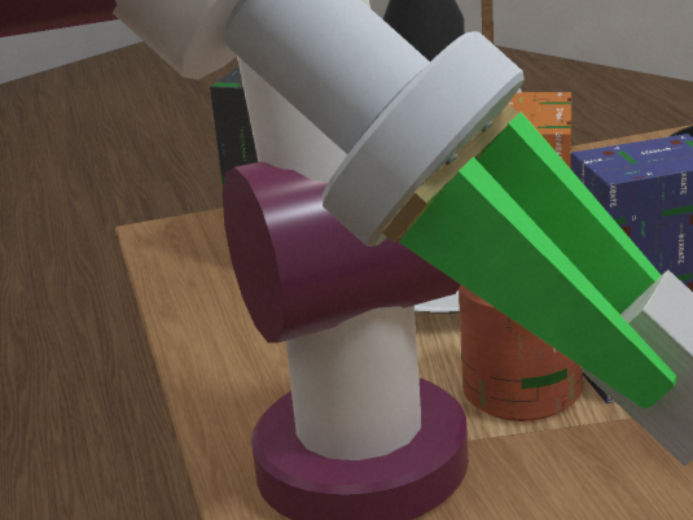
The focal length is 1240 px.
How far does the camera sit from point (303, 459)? I'd estimate 786 millimeters.
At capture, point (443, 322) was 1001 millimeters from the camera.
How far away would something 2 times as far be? Going by the figure you gave, it's 2002 millimeters.
